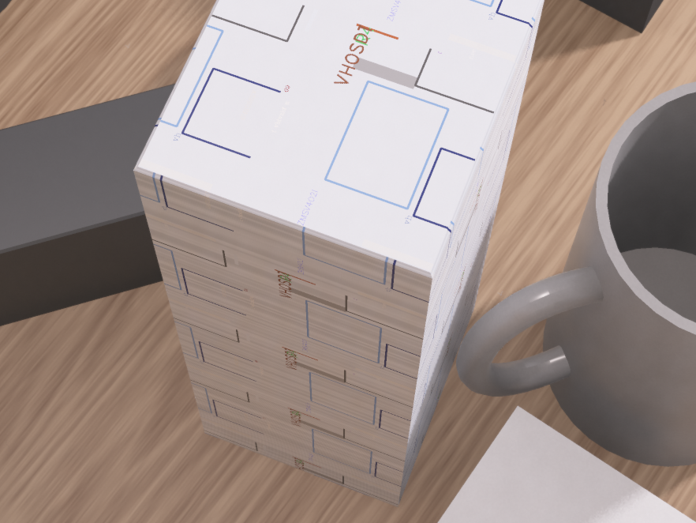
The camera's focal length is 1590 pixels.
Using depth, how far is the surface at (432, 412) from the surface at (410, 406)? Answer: 0.096m
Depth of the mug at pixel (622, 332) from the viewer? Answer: 0.423m
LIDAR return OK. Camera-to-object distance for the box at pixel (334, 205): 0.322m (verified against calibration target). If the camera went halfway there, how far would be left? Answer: 0.161m
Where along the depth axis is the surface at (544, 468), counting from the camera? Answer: 0.452m
